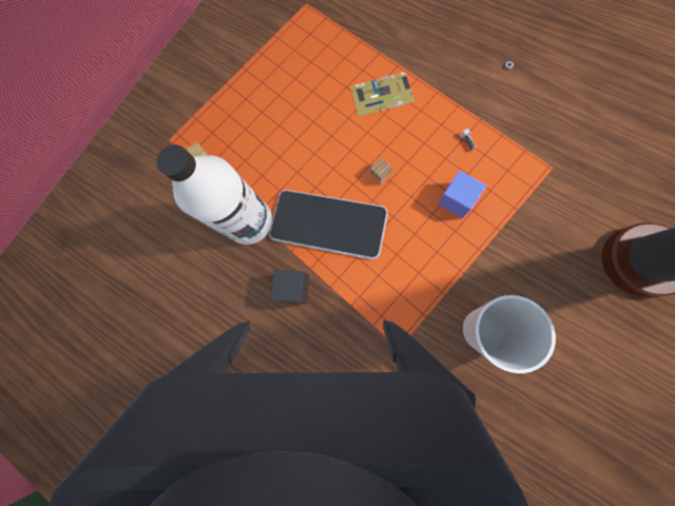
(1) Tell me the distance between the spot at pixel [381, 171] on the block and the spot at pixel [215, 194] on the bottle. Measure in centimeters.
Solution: approximately 22.1 centimeters
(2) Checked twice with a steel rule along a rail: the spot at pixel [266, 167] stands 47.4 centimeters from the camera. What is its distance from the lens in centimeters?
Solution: 47.4 centimeters
